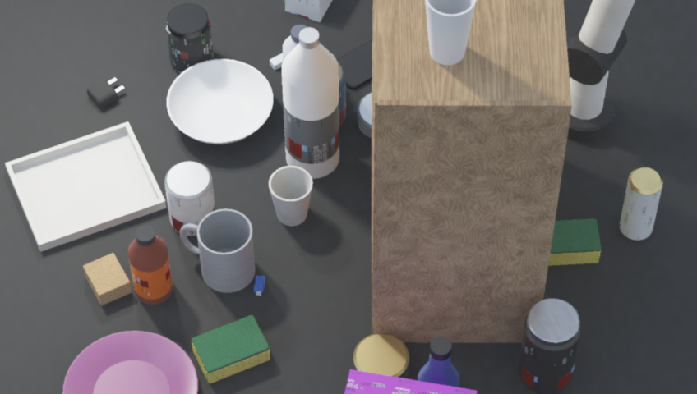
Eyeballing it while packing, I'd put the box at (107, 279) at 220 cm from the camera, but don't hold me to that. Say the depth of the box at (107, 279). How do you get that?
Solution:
Physical span ≈ 5.6 cm
Endpoints: (91, 287), (123, 271)
Span in the image = sqrt((123 - 91)^2 + (287 - 271)^2) = 36 px
Focal length ≈ 1930 px
Distance = focal length * physical span / span in the image = 1930 * 5.6 / 36 = 300.2 cm
